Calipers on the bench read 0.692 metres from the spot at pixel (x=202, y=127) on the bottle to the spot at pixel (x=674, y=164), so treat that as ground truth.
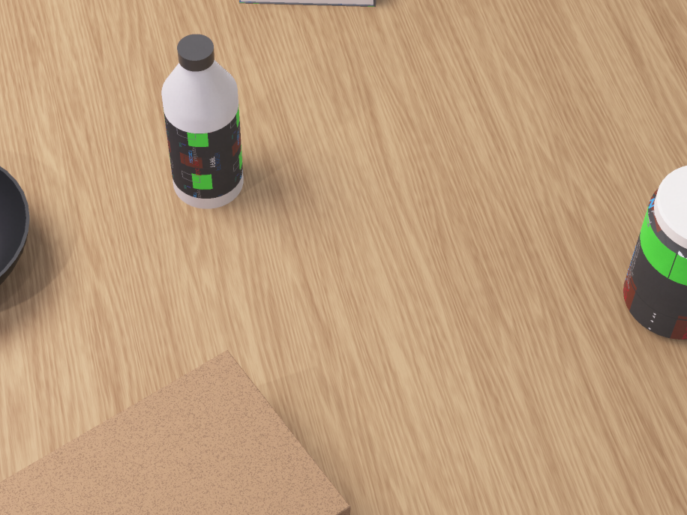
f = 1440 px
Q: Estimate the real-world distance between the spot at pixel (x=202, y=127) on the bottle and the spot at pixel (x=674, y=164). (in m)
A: 0.692 metres.
